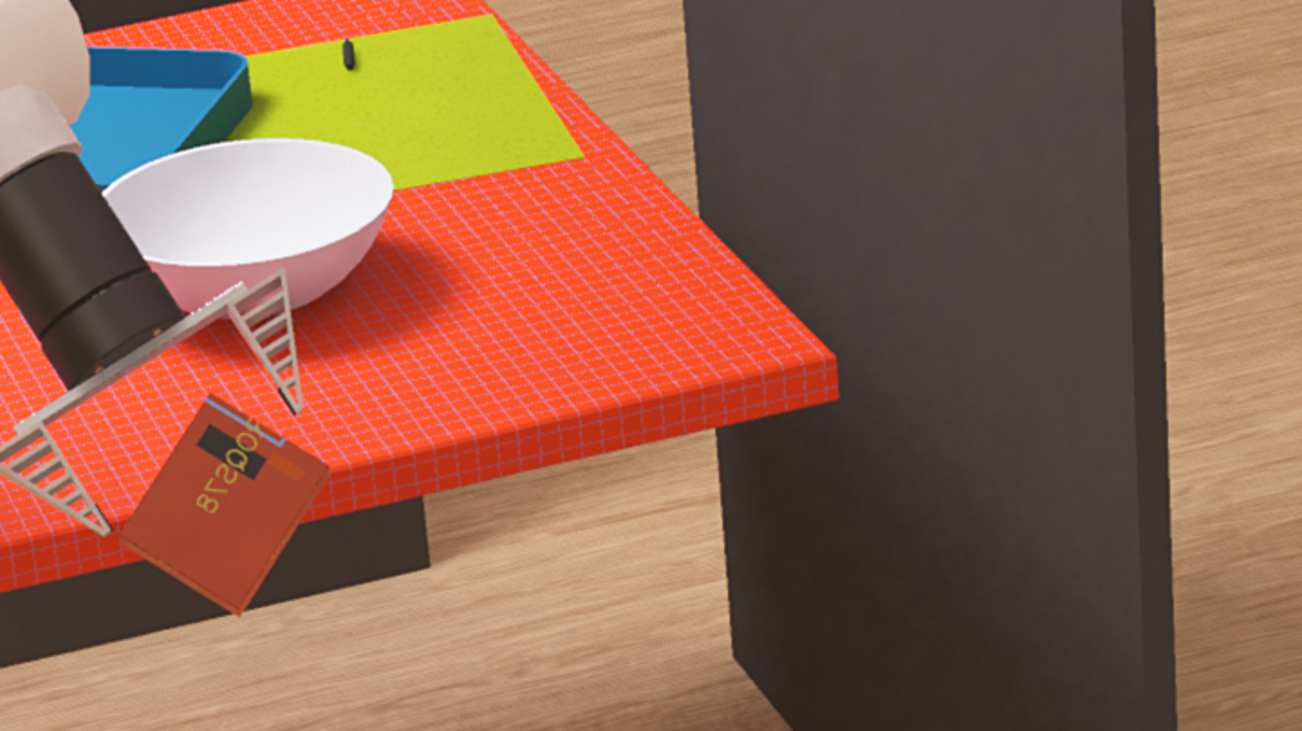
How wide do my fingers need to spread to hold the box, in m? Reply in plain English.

My estimate is 0.07 meters.

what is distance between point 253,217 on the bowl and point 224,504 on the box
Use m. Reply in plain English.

Straight line: 0.54 meters.

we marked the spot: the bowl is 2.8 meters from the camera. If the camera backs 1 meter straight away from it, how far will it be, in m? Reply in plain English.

That would be 3.8 meters.

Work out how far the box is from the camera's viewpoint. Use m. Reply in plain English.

That's 2.27 meters.

